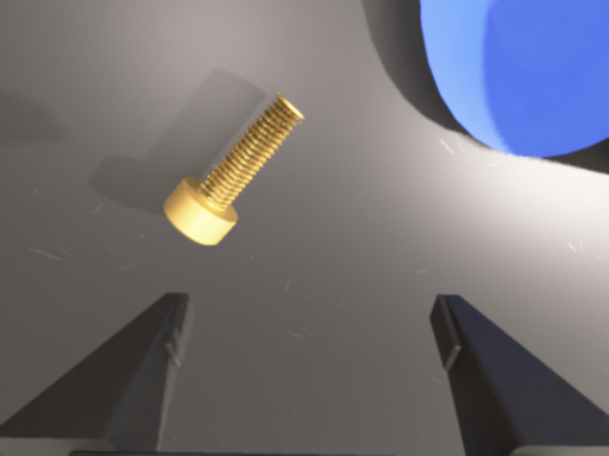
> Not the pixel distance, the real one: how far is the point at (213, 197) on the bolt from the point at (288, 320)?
roughly 11.1 cm
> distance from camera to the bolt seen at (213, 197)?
roughly 16.2 cm
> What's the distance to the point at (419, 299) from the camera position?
roughly 26 cm
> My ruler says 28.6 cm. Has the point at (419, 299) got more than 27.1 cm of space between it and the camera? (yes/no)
yes
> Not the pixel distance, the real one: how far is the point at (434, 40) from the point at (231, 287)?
roughly 17.9 cm
